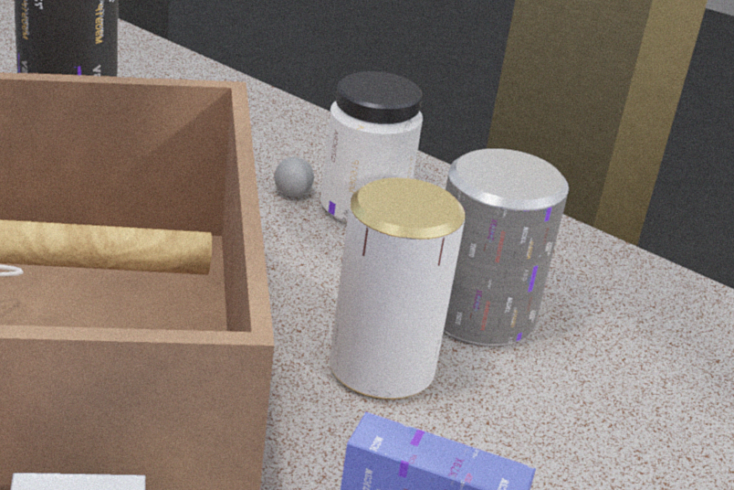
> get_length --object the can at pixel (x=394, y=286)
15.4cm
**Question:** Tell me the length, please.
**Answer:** 15.4cm.

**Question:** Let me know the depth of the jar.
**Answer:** 100cm.

